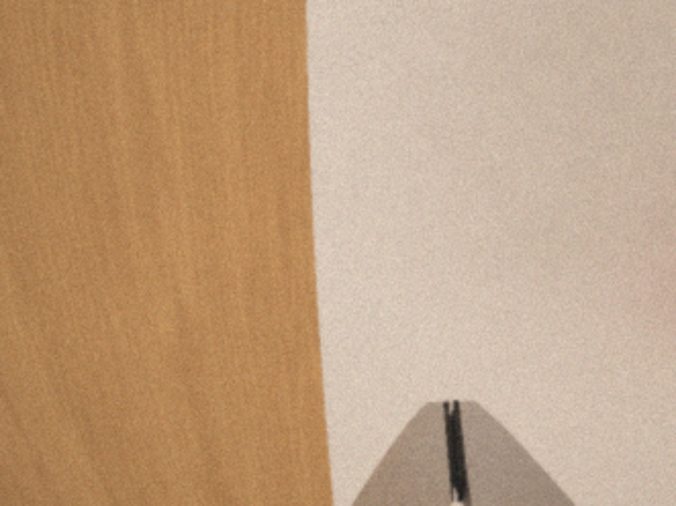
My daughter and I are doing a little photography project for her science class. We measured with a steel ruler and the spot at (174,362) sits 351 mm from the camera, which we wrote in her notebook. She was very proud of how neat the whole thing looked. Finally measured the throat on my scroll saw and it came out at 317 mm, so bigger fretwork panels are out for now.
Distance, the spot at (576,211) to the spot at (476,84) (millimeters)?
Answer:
77
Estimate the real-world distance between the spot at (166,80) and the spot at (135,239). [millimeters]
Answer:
85
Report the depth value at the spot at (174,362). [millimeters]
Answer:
351
